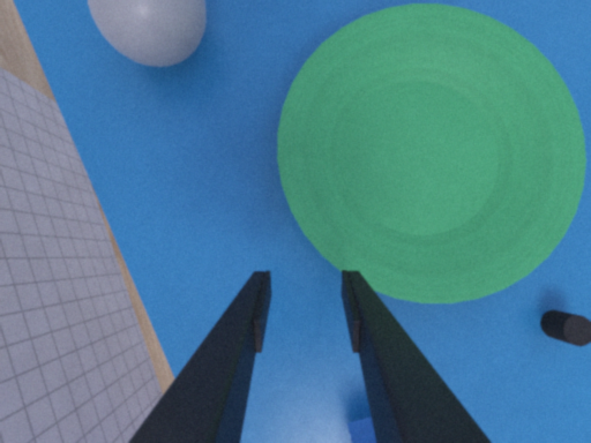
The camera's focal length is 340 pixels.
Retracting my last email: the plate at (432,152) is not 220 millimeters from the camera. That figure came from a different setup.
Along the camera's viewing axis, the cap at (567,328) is 171 millimeters out.
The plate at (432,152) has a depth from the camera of 194 millimeters.
